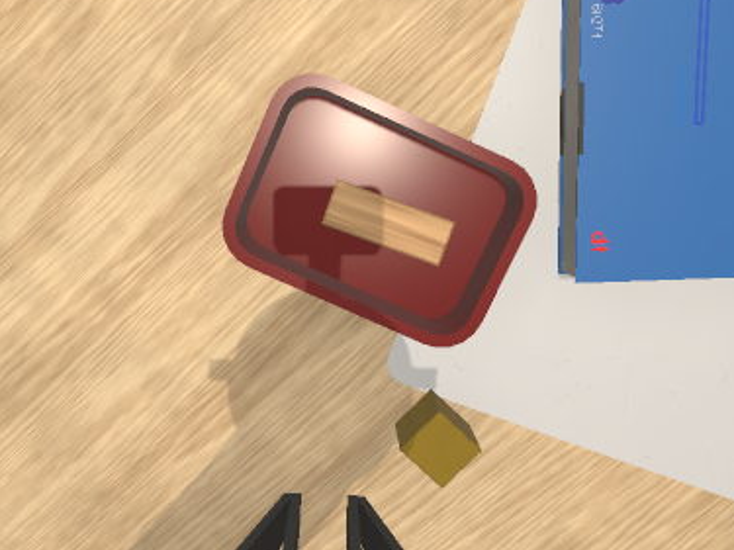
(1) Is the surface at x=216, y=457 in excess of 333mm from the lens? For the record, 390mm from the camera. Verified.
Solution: yes
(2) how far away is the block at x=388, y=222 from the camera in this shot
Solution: 348mm
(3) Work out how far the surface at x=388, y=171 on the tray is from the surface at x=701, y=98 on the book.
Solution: 164mm
